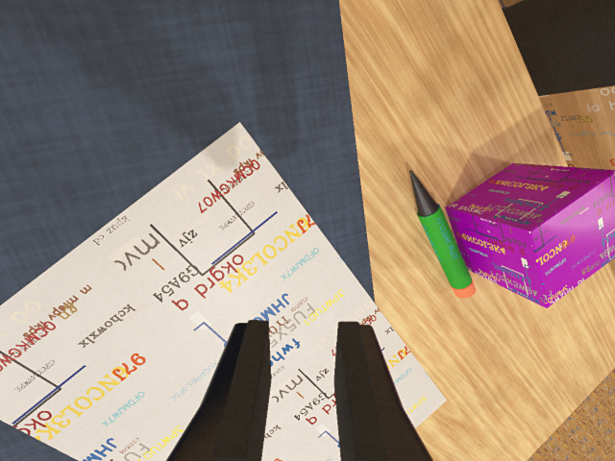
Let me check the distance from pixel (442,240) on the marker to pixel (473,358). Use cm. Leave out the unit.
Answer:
14.1
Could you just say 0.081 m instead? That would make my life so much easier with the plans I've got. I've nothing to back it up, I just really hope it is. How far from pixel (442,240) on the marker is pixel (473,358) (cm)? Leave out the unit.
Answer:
14.1
